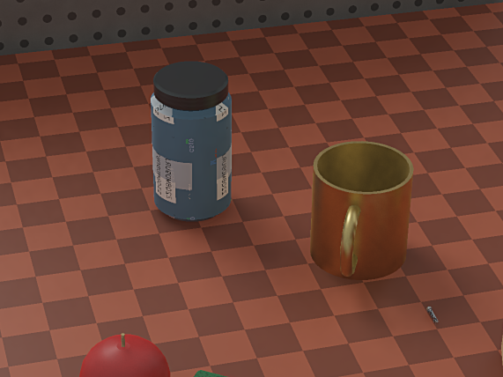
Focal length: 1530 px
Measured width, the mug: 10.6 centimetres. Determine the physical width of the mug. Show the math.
Real span = 10.6 cm (given)
No estimate is needed, so the answer is 10.6 cm.
